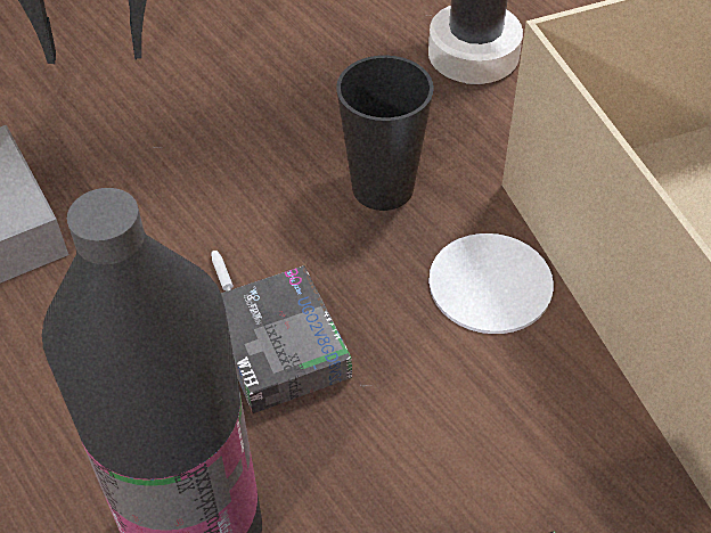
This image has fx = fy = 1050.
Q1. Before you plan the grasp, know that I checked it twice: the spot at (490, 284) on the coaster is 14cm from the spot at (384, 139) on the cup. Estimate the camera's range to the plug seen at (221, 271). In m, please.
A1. 0.825m.

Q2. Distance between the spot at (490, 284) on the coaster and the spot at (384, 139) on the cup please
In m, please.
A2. It comes to 0.14m.

